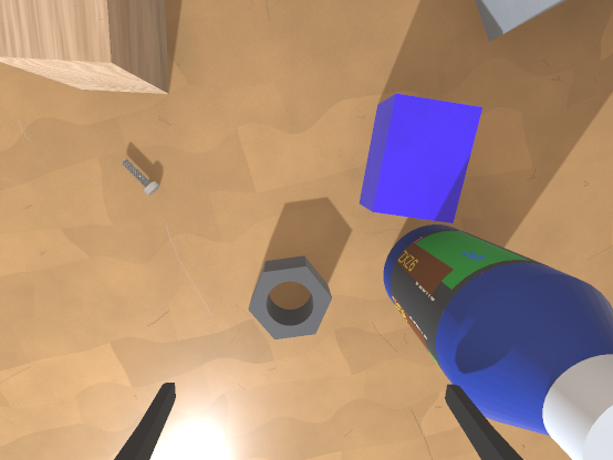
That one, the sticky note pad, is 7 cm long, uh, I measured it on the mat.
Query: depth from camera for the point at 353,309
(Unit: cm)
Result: 20.3 cm
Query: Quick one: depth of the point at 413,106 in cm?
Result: 15.2 cm
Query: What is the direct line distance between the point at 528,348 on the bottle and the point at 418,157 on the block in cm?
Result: 8.8 cm
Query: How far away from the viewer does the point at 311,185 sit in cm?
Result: 18.7 cm
